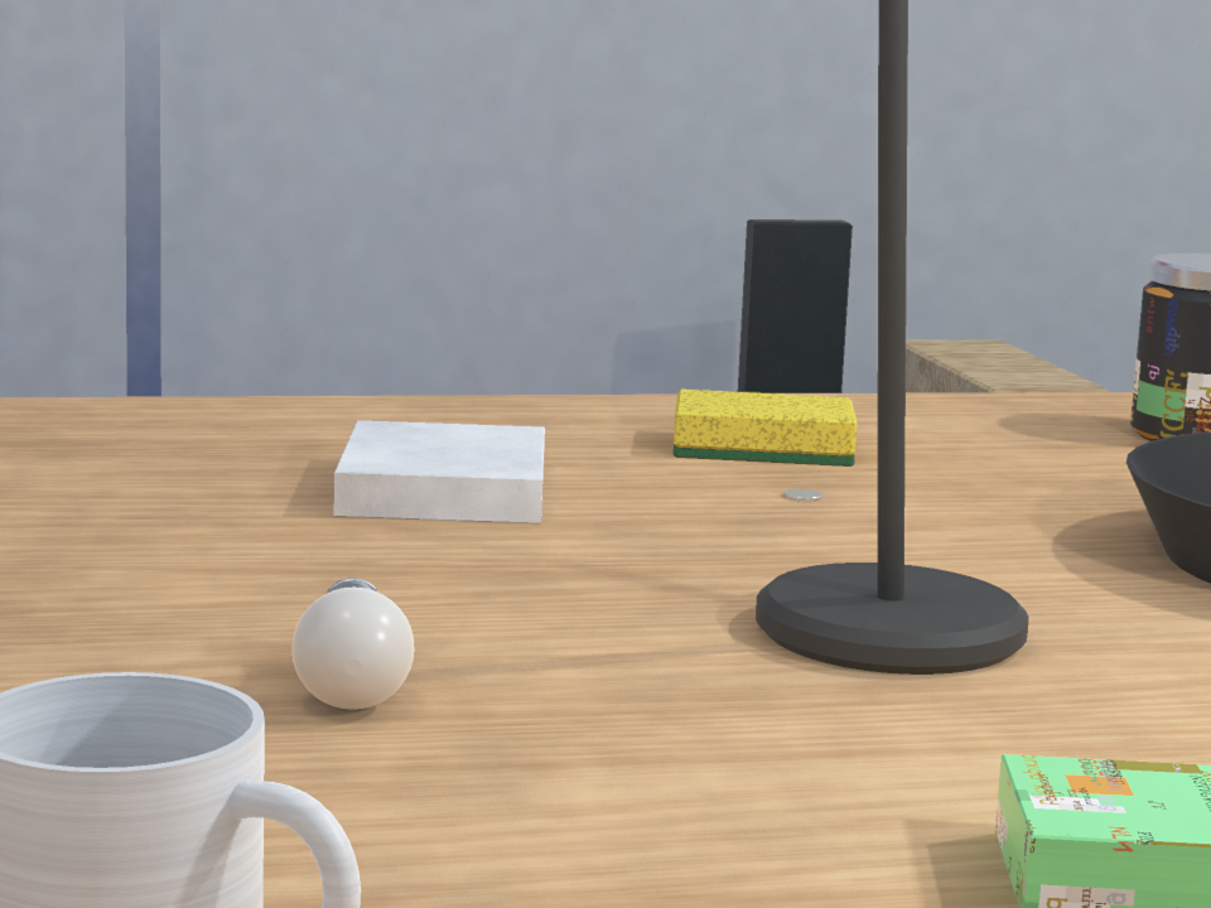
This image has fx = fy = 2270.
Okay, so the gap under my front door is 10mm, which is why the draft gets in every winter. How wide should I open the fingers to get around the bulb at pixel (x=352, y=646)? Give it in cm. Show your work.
Depth ~ 86.6 cm
Endpoints: (310, 692), (396, 605)
Size in pixels = sqrt((396 - 310)**2 + (692 - 605)**2) = 122 px
Actual size = depth * size in pixels / focal length = 86.6 * 122 / 2270 = 4.7 cm
